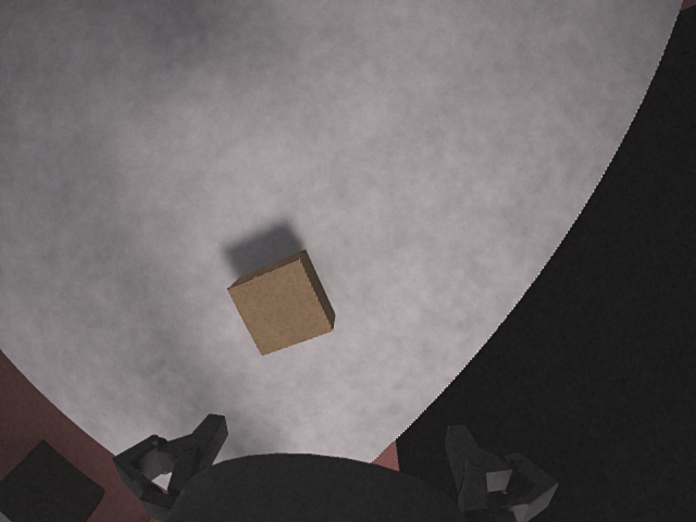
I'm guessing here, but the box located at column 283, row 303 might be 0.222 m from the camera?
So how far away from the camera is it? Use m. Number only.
0.299
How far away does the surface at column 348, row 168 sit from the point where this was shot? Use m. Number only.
0.311
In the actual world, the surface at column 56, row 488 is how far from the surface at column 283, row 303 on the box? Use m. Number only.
2.464
